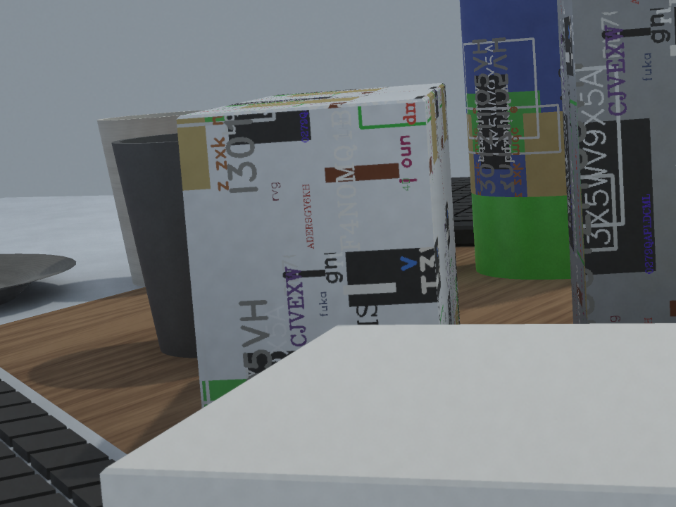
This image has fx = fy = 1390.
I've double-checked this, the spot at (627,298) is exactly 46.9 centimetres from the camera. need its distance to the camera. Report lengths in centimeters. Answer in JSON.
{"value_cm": 46.9}
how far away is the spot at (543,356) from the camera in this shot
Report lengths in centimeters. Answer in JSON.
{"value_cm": 29.7}
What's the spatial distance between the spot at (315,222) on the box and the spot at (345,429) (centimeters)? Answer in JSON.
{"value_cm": 12.8}
